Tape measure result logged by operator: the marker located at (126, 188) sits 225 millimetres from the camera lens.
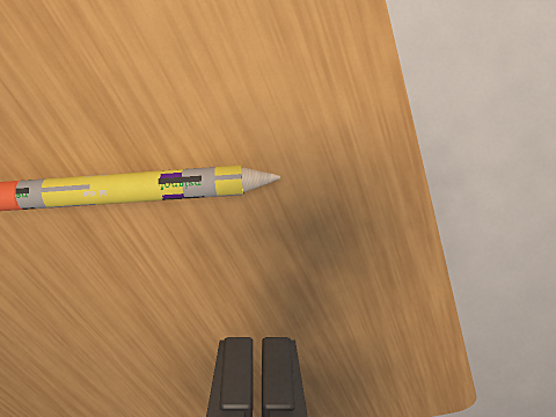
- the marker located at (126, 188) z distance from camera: 225 millimetres
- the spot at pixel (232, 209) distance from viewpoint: 249 millimetres
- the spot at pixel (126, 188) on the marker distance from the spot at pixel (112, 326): 113 millimetres
